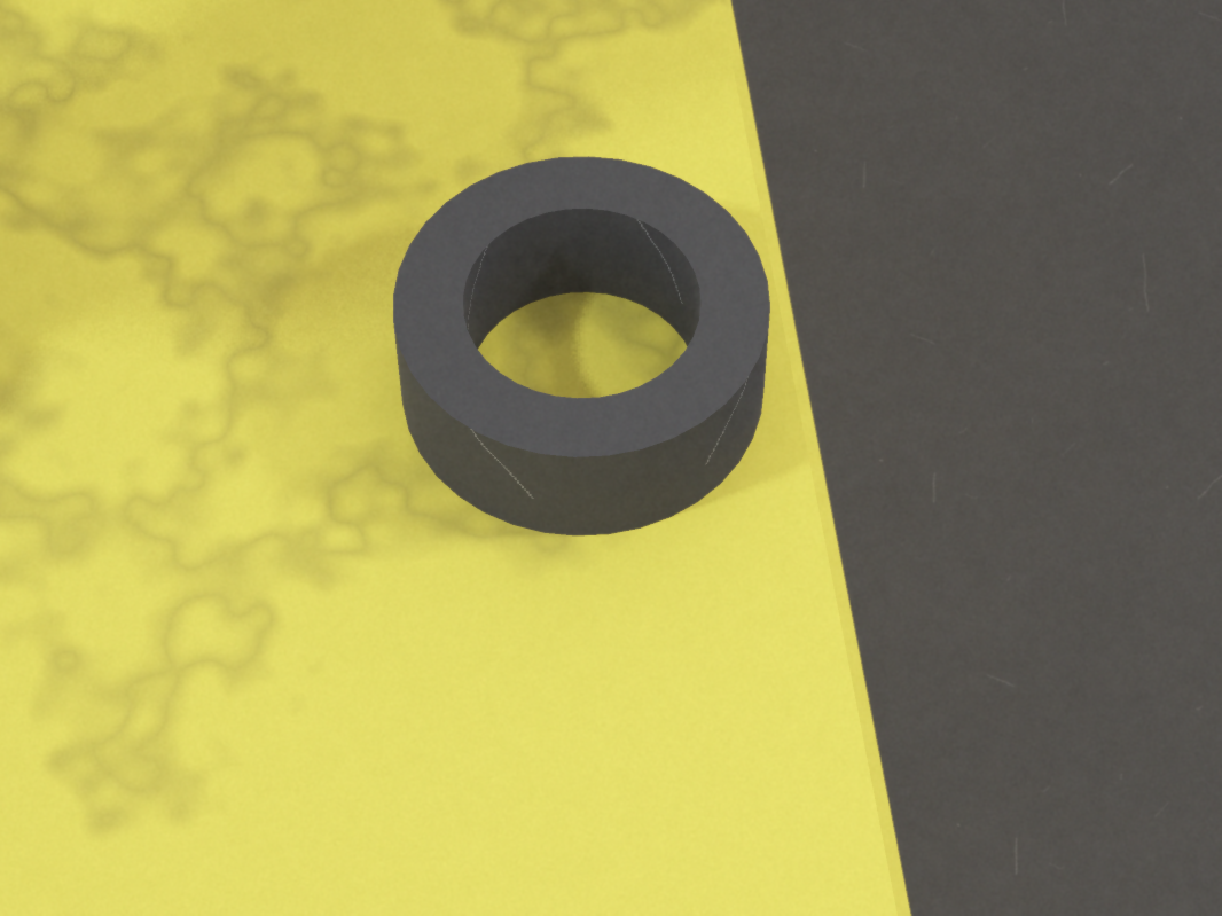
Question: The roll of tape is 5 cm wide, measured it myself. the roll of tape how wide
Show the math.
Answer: Real span = 5.0 cm (from the question)
Answer: 5.0 cm
